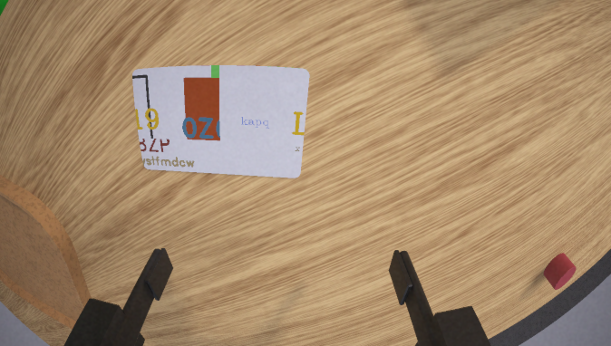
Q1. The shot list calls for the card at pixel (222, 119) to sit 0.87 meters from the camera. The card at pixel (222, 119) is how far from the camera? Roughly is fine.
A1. around 0.12 meters

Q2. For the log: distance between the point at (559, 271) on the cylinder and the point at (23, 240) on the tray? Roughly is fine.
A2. around 0.55 meters

